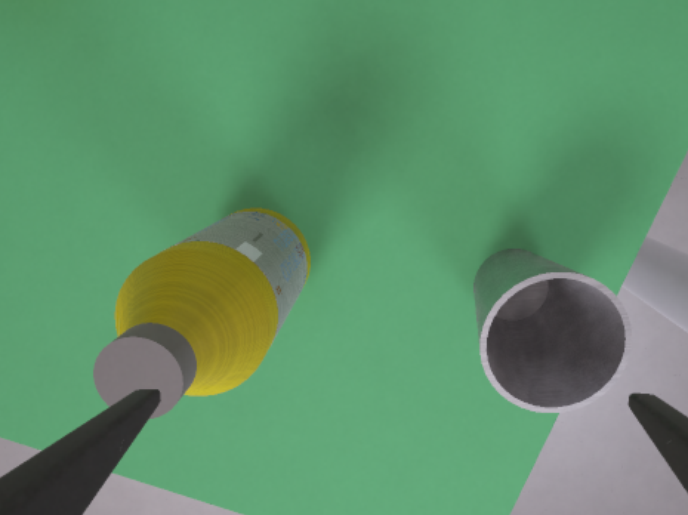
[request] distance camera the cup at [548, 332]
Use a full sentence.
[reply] The distance from the camera to the cup at [548, 332] is 31.1 cm.
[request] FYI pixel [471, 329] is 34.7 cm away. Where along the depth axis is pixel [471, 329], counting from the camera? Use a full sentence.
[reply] The range from the camera to pixel [471, 329] is 34.7 cm.
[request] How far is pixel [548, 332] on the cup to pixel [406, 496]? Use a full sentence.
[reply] Between pixel [548, 332] on the cup and pixel [406, 496], the distance is 16 cm.
